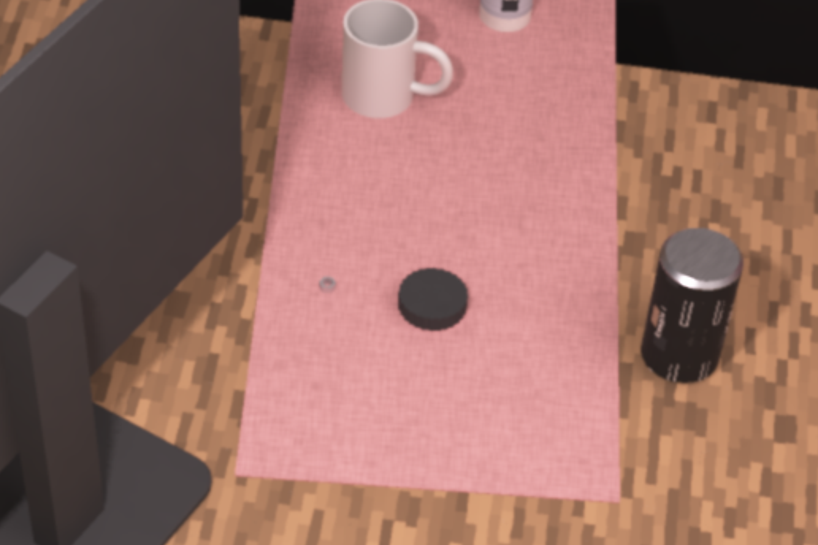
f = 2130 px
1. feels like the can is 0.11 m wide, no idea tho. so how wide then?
My estimate is 0.06 m.
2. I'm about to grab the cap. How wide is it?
Probably around 0.06 m.
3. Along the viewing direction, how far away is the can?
Estimated at 1.67 m.
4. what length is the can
That's around 0.13 m.
